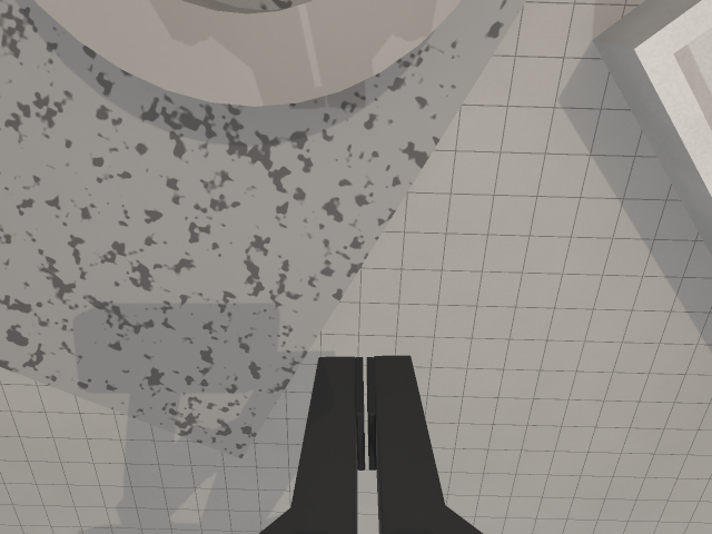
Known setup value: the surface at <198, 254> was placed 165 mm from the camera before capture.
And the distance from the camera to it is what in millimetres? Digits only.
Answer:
165
